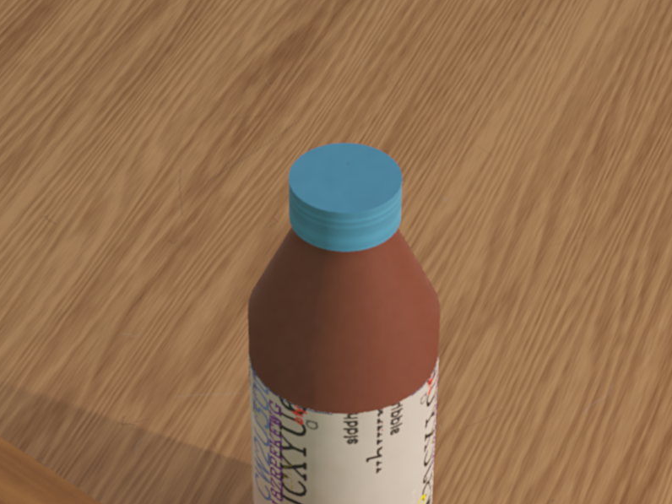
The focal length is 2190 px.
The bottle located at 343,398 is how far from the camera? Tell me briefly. Its depth is about 59.3 cm.
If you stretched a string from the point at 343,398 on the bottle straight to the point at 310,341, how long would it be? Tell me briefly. I get 1.9 cm.
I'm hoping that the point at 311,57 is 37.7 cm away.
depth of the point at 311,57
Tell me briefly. The camera is 88.3 cm from the point at 311,57.
